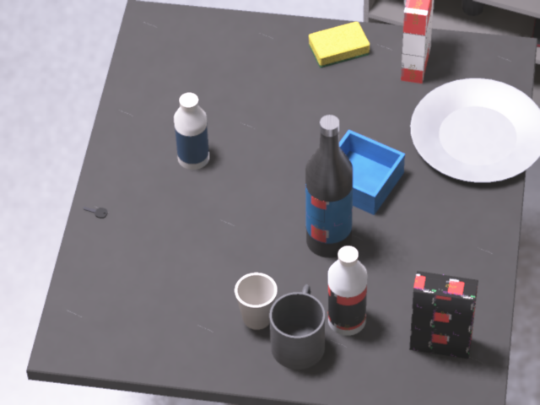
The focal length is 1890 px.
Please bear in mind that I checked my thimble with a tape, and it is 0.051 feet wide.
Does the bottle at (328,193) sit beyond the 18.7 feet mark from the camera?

No.

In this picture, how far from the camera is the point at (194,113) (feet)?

10.3 feet.

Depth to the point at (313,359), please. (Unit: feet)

9.8 feet.

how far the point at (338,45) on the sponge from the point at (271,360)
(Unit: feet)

2.2 feet.

